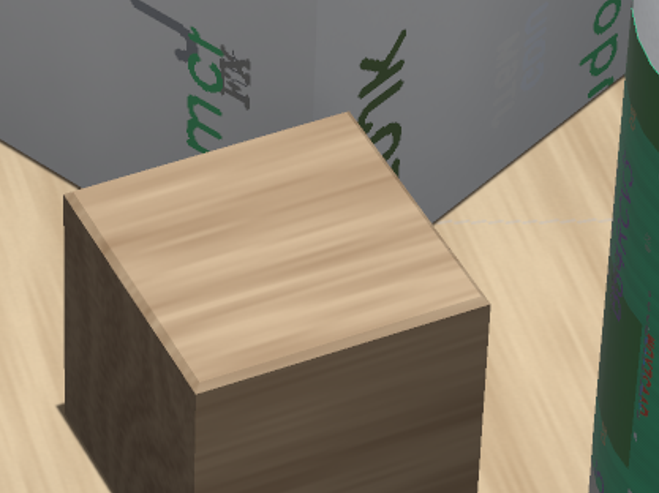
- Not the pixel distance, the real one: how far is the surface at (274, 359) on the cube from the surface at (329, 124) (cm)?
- 4.8 cm
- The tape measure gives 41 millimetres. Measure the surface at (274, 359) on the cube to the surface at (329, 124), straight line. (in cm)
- 4.1 cm
